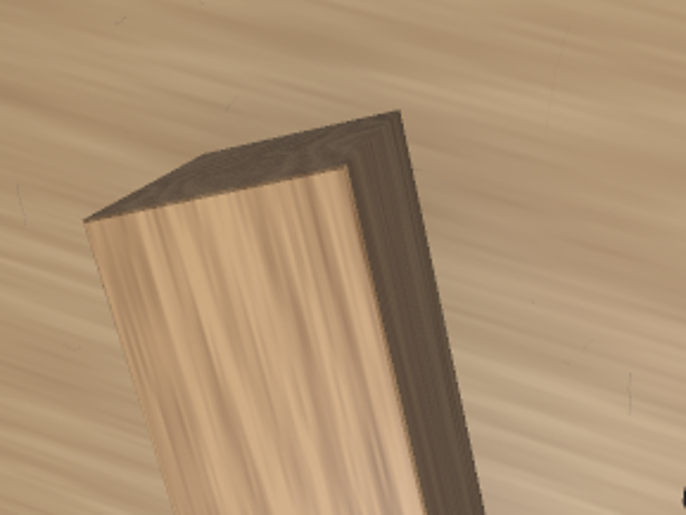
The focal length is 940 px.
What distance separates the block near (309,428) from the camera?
16.3 centimetres
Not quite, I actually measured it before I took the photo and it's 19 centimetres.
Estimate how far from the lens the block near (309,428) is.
19 centimetres
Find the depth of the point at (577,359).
25.7 centimetres
